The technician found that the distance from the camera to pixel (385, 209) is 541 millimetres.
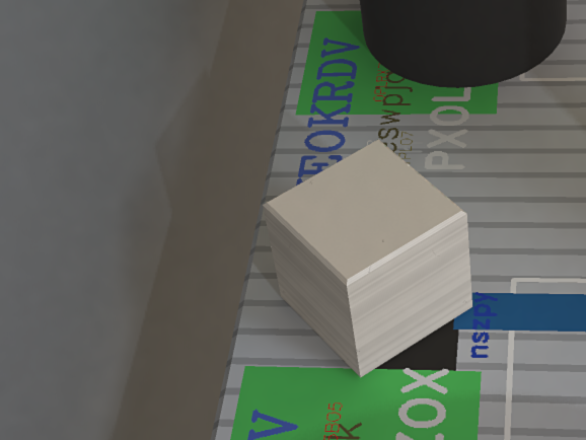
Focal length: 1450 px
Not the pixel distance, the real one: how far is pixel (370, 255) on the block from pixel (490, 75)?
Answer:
172 millimetres
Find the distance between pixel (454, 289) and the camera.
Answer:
559 millimetres
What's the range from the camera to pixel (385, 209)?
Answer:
541 millimetres
